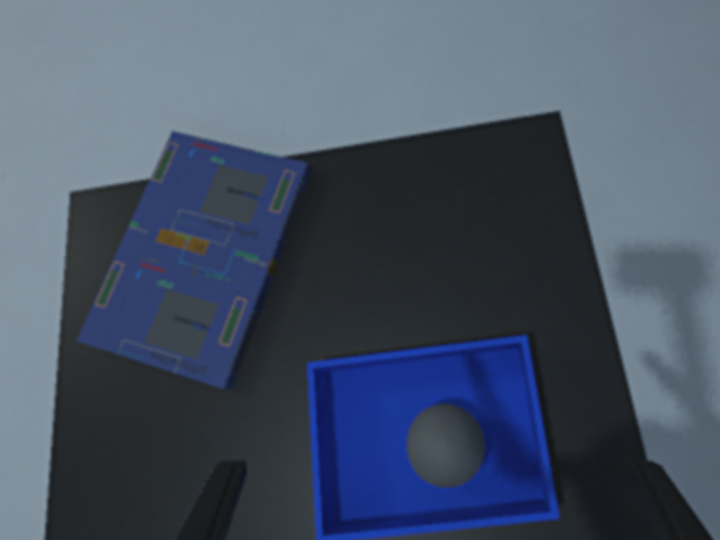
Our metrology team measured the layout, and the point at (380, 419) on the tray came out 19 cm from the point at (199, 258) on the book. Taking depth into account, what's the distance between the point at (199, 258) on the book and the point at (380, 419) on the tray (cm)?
19

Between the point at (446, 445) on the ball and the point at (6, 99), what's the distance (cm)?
51.8

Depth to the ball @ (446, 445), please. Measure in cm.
38.9

